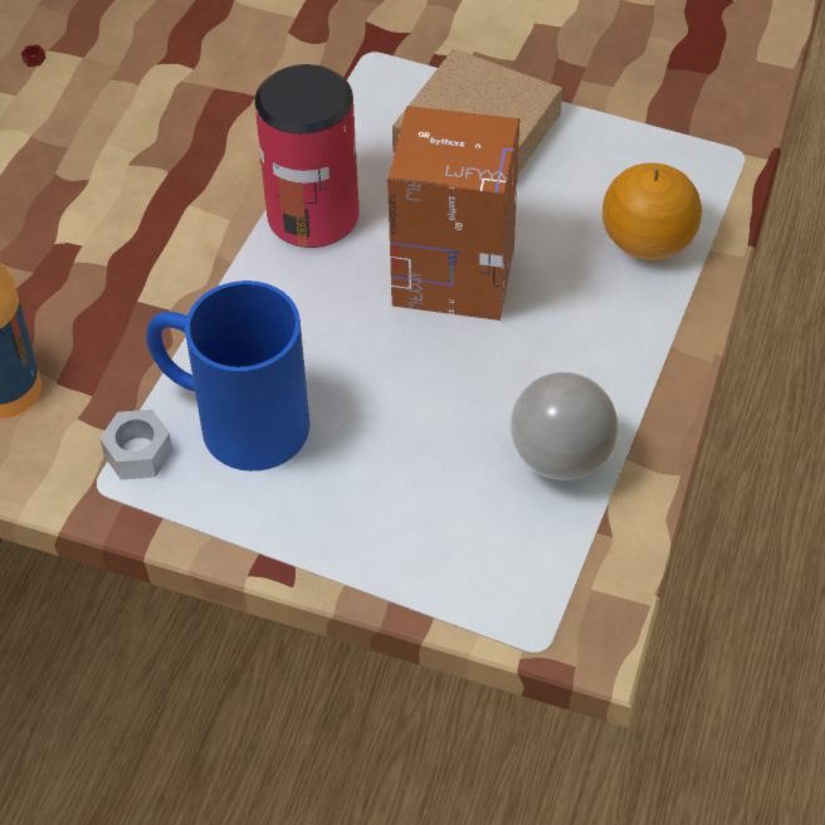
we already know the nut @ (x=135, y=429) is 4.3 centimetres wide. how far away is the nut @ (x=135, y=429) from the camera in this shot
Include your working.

True span ≈ 4.3 cm, as given
Edges: (103, 447), (170, 442)
Apparent span = √((170 − 103)² + (447 − 442)²) = 67 px
Focal length ≈ 1800 px
Distance from the camera = focal length × true span ÷ apparent span = 1800 × 4.3 ÷ 67 = 115.5 cm
